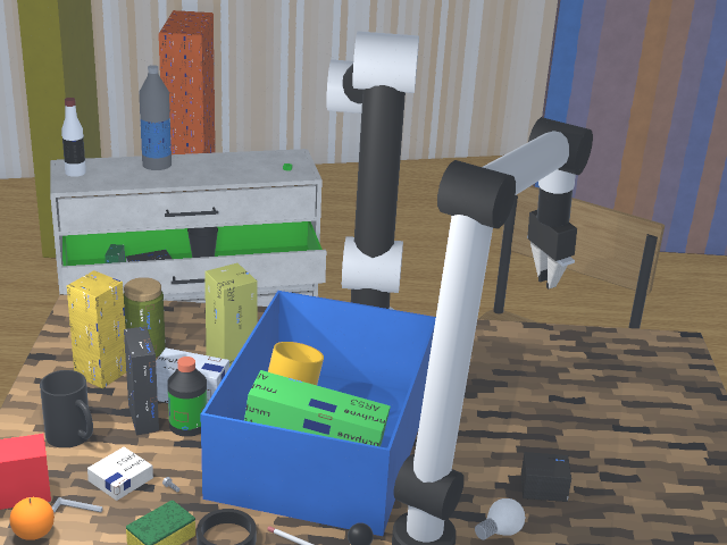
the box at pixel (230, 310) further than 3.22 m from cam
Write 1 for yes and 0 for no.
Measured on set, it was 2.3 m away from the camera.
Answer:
0
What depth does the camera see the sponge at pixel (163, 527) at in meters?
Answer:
It's 1.93 m away.
